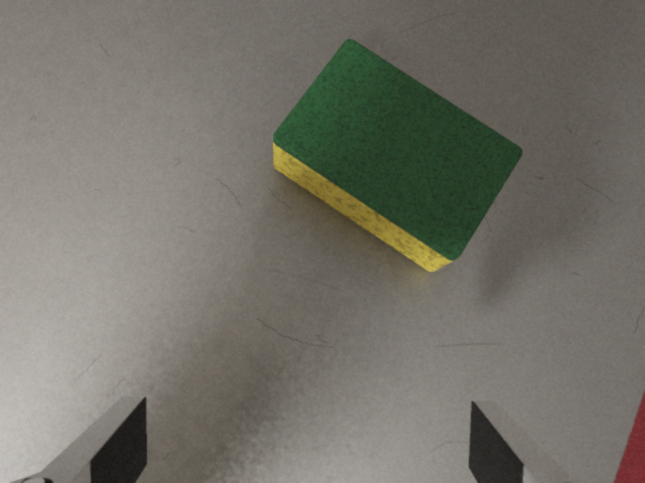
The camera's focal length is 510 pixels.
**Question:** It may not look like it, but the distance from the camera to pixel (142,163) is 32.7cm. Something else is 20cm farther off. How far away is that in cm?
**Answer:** 52.7cm

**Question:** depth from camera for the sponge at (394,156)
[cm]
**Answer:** 29.1cm

